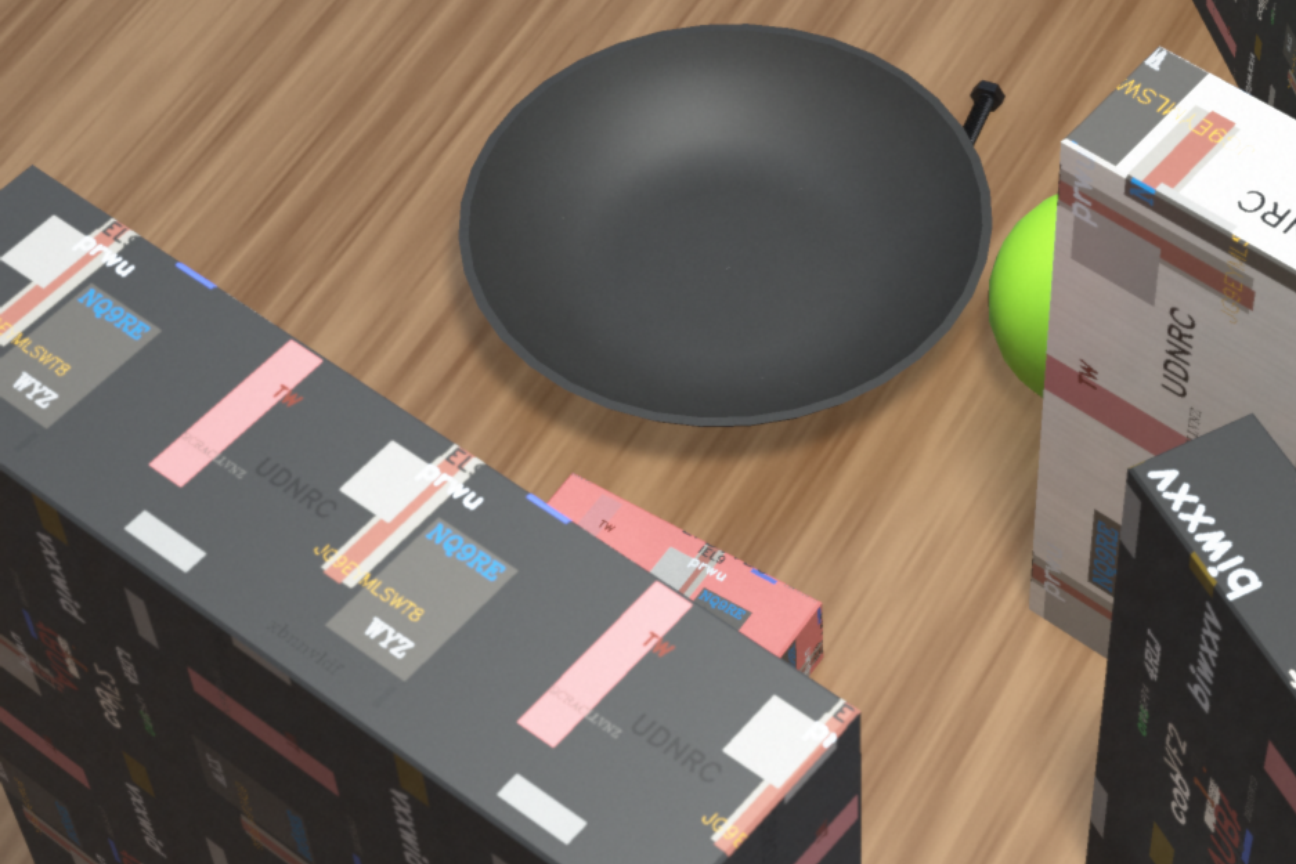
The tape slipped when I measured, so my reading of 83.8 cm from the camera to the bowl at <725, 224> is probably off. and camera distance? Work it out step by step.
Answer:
Real span ≈ 15.7 cm
Endpoints: (459, 225), (992, 225)
Apparent span = 992 - 459 = 533 px
Focal length ≈ 3170 px
Depth = focal length * real span / apparent span = 3170 * 15.7 / 533 = 93.4 cm
